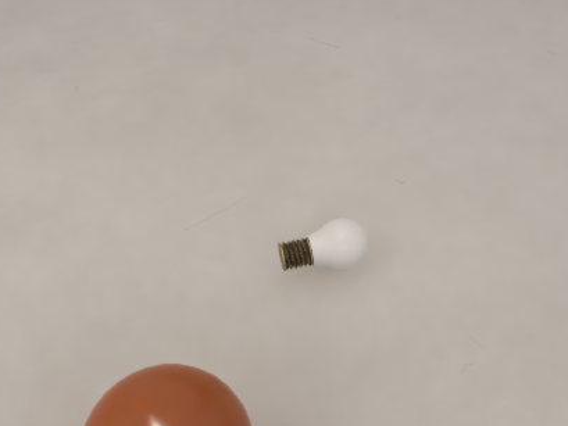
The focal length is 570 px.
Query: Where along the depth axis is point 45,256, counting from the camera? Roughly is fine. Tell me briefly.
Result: Around 29cm.
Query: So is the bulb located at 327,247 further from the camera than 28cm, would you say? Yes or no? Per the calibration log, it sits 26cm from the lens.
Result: No
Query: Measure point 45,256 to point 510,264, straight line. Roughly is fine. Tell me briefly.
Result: Straight line: 23cm.
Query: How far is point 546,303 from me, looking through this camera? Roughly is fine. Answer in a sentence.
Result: It's 25cm away.
